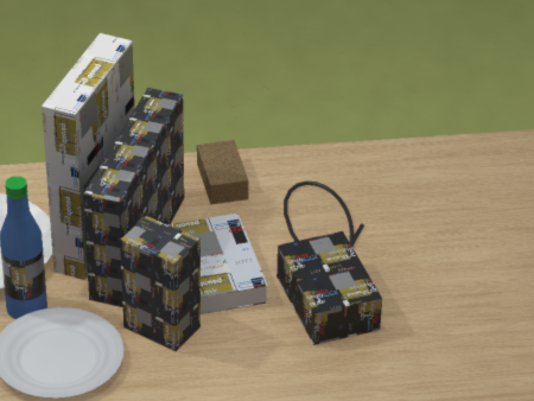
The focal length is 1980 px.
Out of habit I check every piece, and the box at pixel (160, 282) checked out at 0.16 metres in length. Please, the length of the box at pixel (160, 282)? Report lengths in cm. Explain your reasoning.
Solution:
True size ≈ 16.0 cm (as stated)
Answer: 16.0 cm
